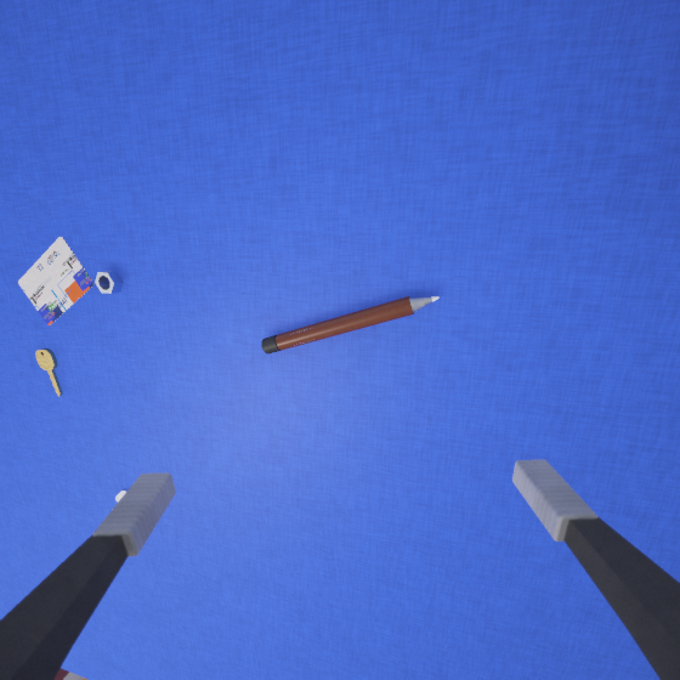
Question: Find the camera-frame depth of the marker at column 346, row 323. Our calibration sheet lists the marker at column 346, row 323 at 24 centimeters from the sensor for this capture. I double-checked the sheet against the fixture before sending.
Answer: 24 centimeters

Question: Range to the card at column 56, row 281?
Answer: 31.5 centimeters

